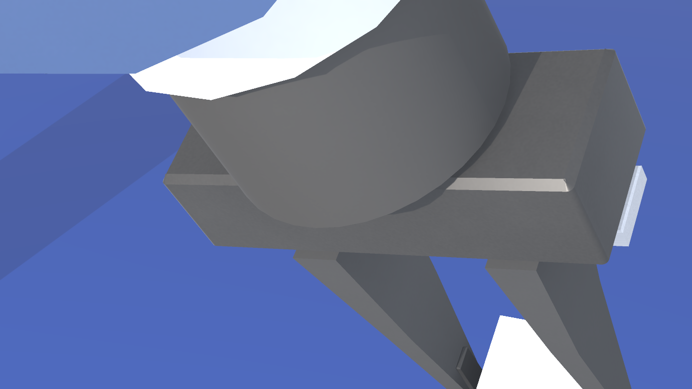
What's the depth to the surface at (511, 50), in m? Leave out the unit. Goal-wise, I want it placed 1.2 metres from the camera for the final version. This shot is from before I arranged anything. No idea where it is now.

1.11

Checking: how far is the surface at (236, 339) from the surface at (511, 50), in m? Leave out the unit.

0.419

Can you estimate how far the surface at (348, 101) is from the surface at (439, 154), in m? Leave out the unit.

0.028

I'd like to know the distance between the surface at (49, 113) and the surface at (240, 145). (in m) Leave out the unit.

0.792

